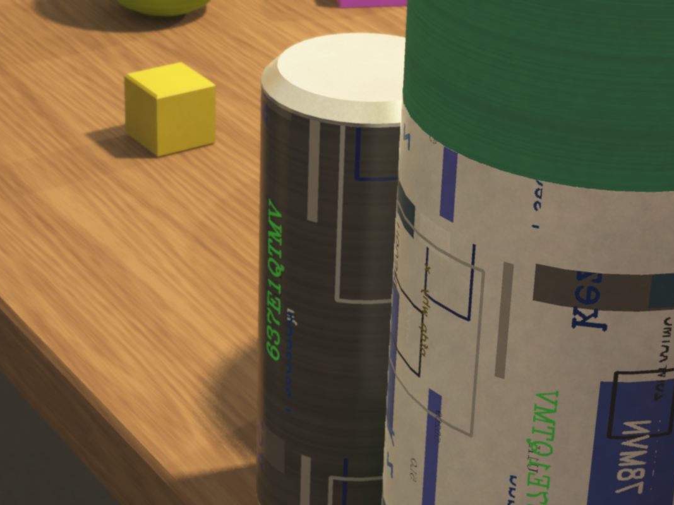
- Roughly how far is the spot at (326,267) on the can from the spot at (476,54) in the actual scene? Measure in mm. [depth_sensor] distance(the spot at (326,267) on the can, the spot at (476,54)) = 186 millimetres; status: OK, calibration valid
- 186 millimetres
